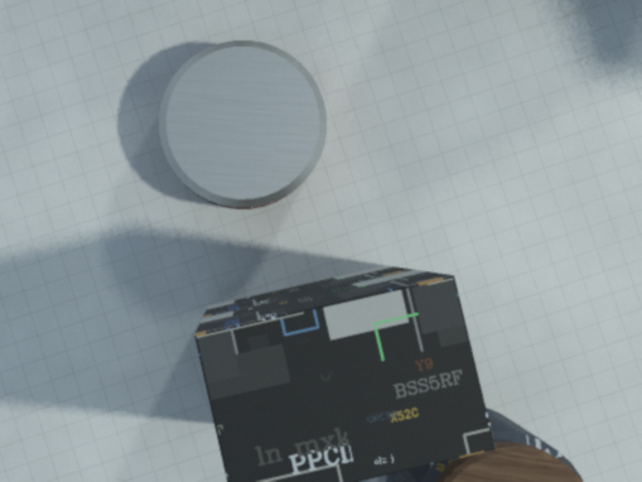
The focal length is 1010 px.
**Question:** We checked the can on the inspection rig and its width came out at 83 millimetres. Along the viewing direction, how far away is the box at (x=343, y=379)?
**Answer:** That's 364 millimetres.

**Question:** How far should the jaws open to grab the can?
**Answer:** The stated value is 83 millimetres.

